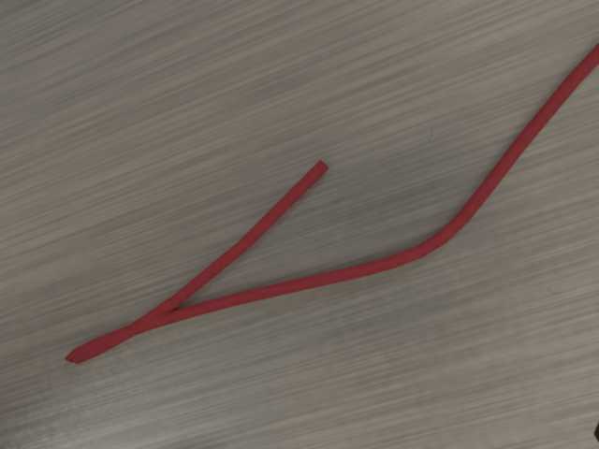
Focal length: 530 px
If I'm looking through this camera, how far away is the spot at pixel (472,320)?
153 millimetres
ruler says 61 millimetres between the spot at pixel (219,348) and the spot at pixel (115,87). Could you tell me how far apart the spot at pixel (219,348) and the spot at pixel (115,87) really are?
61 millimetres
